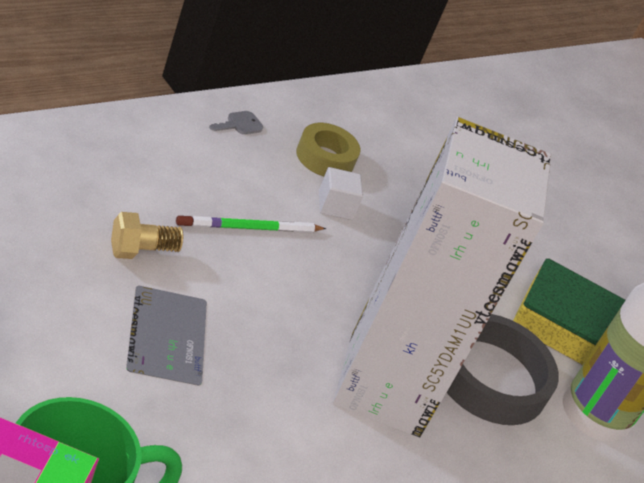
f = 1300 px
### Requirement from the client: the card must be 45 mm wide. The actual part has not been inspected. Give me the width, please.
Close to 54 mm.

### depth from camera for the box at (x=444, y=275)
847 mm from the camera.

